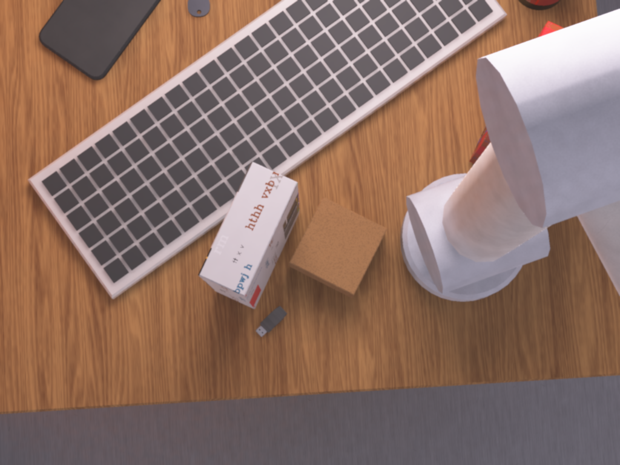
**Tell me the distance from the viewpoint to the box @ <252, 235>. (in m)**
0.95m

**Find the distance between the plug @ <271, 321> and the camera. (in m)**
1.115m

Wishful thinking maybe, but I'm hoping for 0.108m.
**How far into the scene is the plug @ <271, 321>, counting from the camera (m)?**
1.115m

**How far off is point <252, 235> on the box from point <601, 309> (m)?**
0.353m

